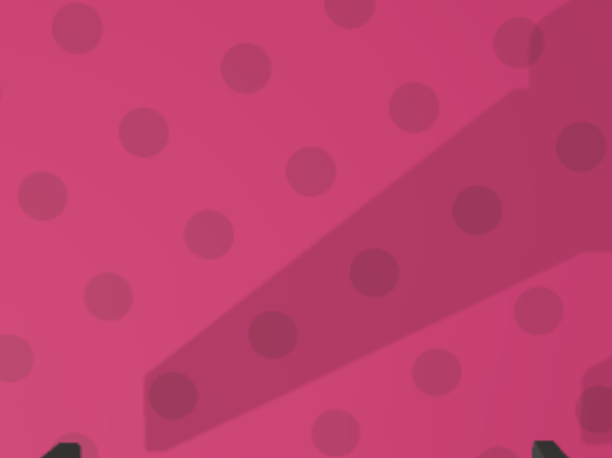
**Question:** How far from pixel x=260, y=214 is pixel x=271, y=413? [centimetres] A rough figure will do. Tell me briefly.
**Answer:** Roughly 4 cm.

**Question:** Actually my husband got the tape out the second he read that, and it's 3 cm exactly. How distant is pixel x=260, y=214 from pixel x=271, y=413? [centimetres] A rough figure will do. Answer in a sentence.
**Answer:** I get 3 cm.

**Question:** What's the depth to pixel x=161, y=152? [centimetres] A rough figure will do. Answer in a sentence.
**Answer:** That's 12 cm.

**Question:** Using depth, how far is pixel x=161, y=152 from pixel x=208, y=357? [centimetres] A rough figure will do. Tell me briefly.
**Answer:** Straight line: 3 cm.

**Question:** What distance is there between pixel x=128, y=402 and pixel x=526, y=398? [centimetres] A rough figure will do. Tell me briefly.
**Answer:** Straight line: 6 cm.

